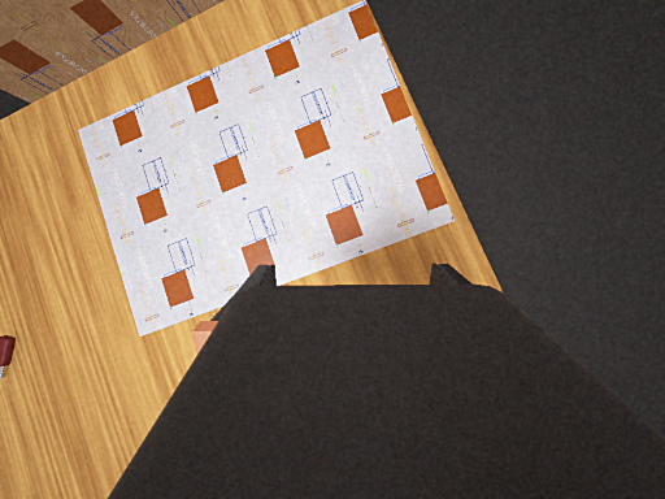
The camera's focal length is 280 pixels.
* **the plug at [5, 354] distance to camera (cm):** 26
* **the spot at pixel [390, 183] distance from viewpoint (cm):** 24
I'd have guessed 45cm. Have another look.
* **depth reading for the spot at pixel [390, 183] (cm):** 24
